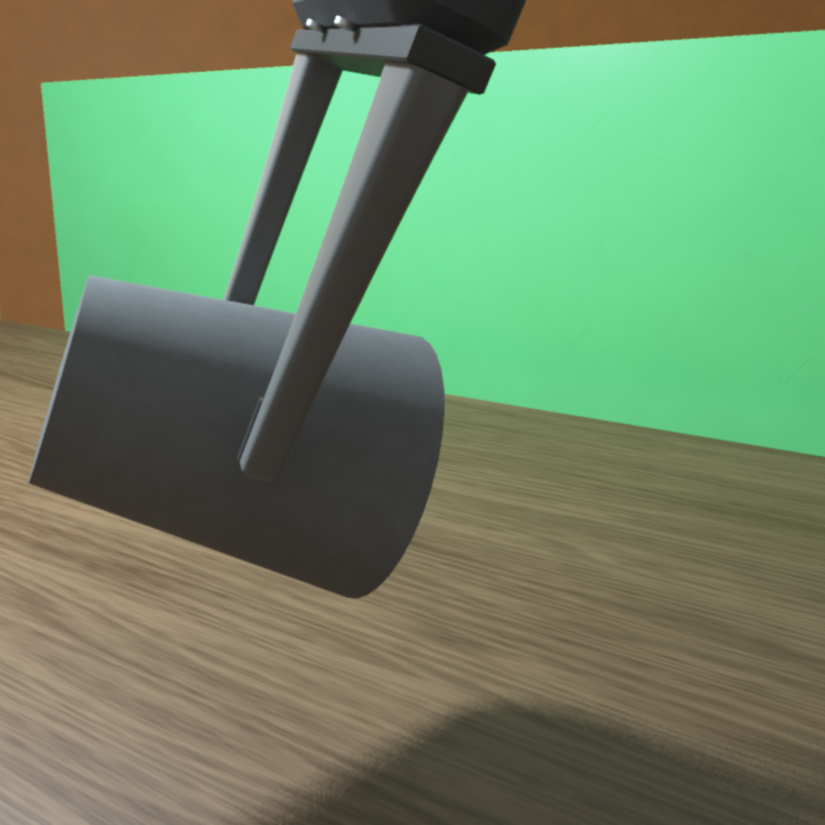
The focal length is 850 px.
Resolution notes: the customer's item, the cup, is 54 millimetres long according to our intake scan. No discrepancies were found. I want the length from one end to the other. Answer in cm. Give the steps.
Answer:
True span ≈ 5.4 cm (from the question)
Answer: 5.4 cm
